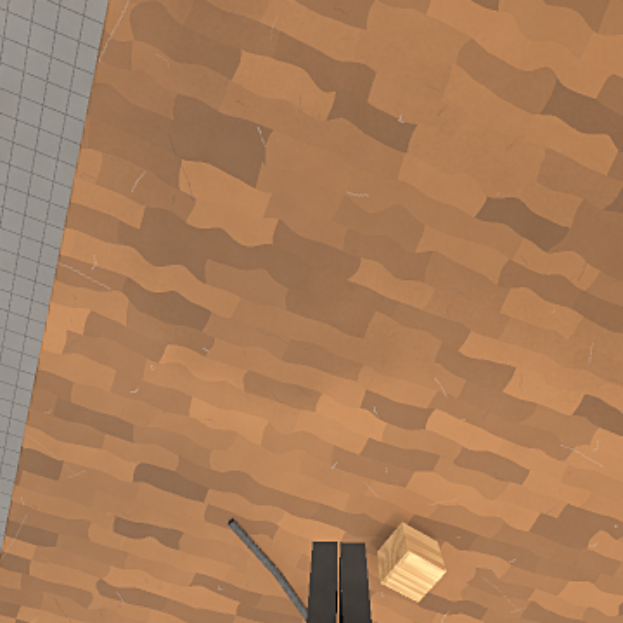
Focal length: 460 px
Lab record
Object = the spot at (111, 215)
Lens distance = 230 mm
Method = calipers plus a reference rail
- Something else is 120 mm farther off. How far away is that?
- 350 mm
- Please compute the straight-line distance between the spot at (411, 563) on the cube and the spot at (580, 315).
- 161 mm
